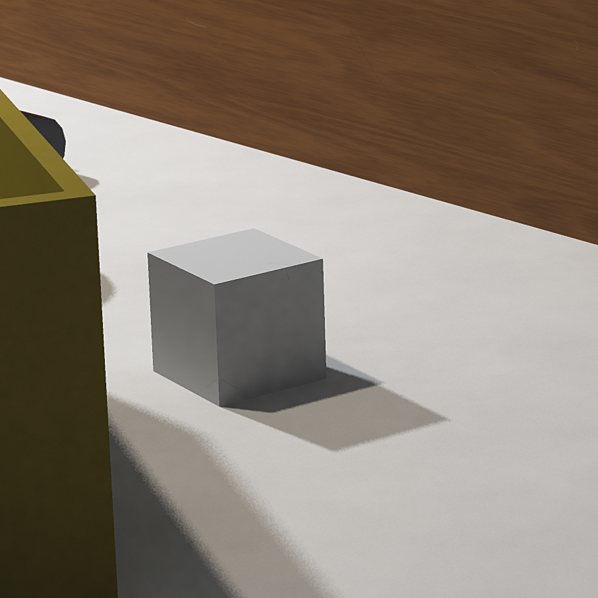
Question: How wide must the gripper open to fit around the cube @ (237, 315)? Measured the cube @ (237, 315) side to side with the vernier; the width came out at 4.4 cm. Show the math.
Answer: True span = 4.4 cm (as stated)
Answer: 4.4 cm
